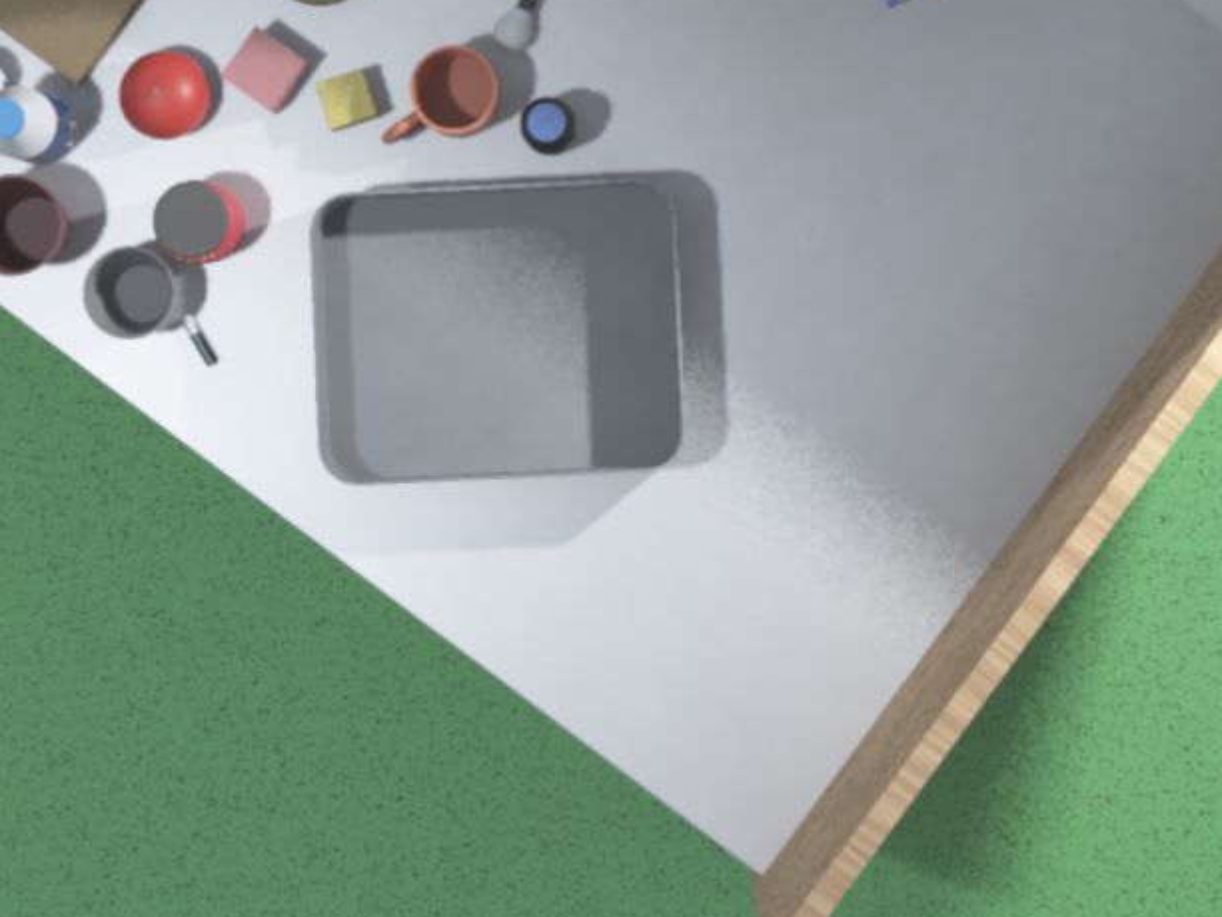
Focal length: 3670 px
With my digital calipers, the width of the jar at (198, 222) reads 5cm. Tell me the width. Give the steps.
True size = 5.0 cm (your figure)
So the width is 5.0 cm.
